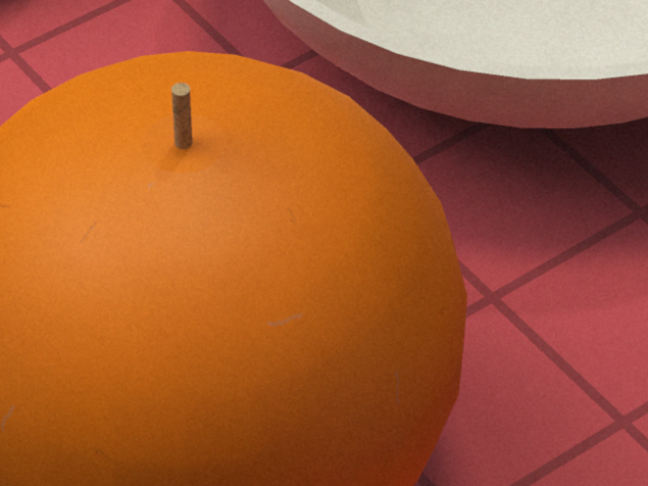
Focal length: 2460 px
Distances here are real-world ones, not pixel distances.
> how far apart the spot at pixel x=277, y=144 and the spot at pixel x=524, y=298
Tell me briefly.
~92 mm
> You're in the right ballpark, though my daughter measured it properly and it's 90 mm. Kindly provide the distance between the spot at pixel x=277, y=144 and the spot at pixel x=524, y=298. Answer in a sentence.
I get 90 mm.
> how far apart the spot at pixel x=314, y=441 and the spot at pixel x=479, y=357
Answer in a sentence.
It comes to 81 mm.
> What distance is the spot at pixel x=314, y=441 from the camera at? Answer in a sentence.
It's 326 mm away.
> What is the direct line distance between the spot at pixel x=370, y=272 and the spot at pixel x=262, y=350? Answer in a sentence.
I get 19 mm.
